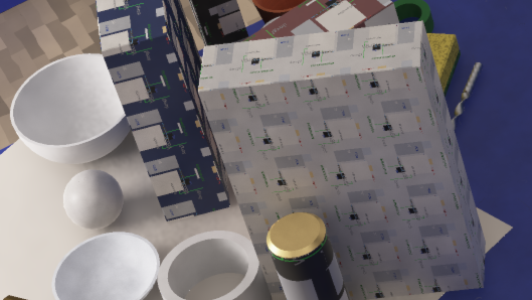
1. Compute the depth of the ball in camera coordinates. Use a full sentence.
Seen from the camera, the ball lies at a depth of 293 centimeters.
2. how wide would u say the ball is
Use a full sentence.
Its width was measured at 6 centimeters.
Width-wise, the ball comes in at 6 centimeters.
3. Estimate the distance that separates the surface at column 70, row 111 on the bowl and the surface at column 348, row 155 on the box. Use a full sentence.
From the surface at column 70, row 111 on the bowl to the surface at column 348, row 155 on the box it is 51 centimeters.
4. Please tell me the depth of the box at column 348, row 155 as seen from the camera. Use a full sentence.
Measured from the camera, the box at column 348, row 155 is 291 centimeters away.
